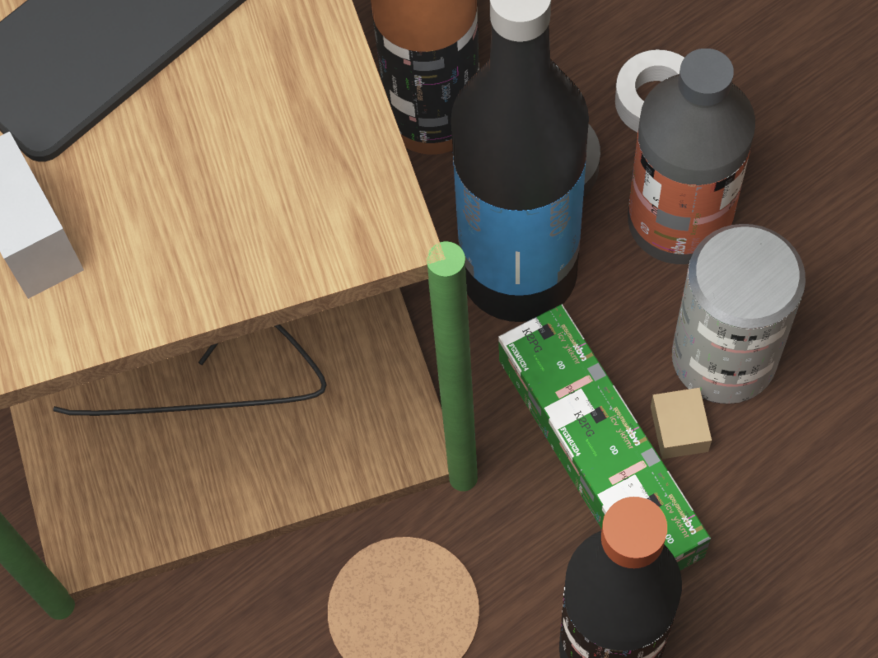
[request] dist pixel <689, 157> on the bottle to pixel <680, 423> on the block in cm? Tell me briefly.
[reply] Around 16.4 cm.
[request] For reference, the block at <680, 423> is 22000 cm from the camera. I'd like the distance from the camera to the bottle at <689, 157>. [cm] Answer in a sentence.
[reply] That's 100.4 cm.
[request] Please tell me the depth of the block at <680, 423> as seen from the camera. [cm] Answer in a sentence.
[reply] About 105.3 cm, going by the photo. Is 22000 cm a typo?
